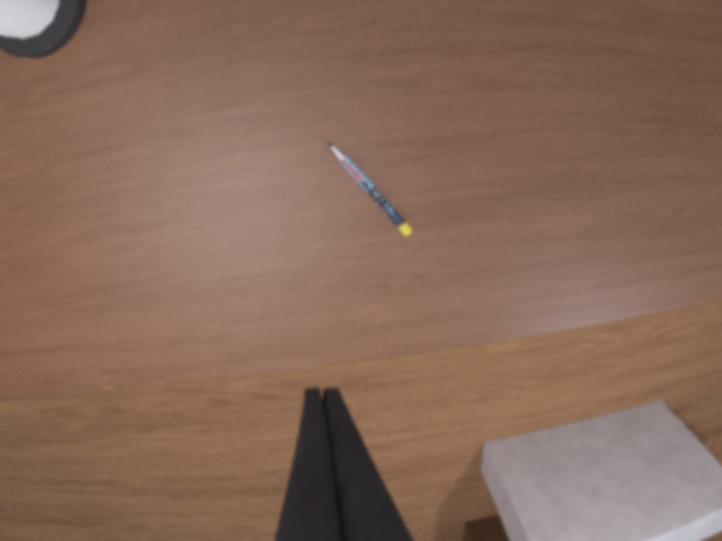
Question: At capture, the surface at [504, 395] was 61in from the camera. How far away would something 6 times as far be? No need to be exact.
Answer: 366in

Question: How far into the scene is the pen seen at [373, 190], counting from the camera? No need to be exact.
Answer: 16in

